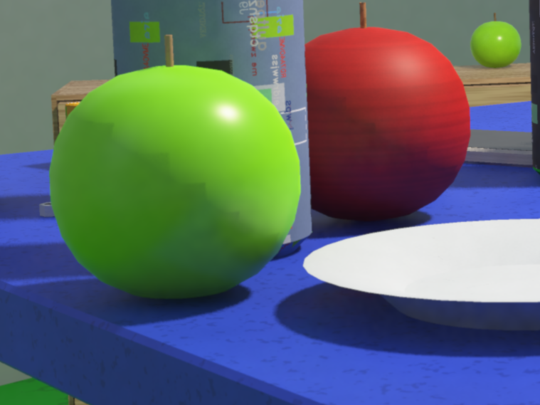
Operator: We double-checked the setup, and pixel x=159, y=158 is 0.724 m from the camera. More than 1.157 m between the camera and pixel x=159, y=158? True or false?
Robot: False.
